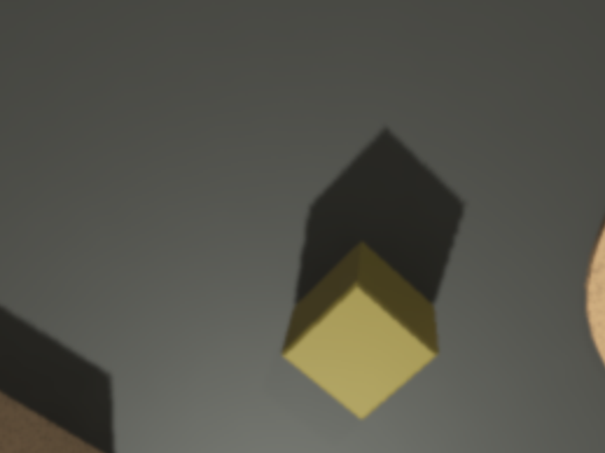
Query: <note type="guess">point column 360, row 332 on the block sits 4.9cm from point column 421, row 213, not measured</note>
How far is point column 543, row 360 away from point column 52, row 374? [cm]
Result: 15.1
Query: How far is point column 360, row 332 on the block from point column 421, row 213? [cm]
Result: 4
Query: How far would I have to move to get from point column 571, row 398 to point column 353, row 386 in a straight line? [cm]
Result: 7.5
